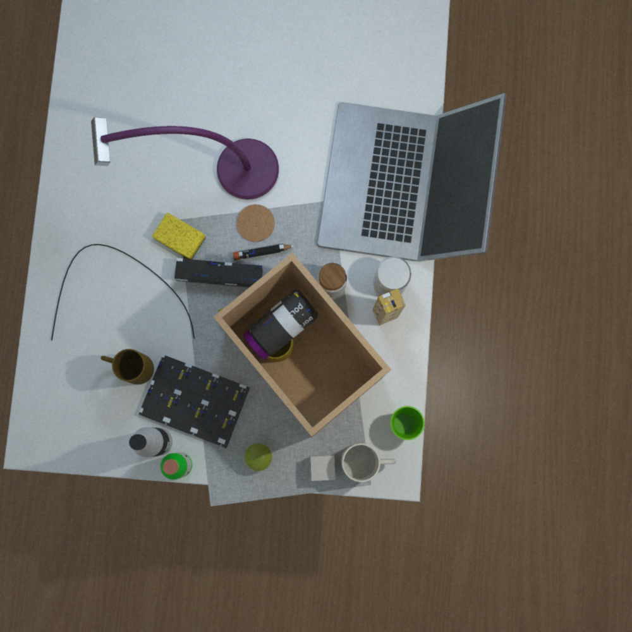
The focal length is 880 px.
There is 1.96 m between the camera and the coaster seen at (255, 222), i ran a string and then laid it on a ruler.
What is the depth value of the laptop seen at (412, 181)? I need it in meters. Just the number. 1.96
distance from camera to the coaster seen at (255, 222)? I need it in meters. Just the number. 1.96
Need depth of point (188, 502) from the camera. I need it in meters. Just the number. 2.52
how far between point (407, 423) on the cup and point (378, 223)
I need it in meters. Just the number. 0.44
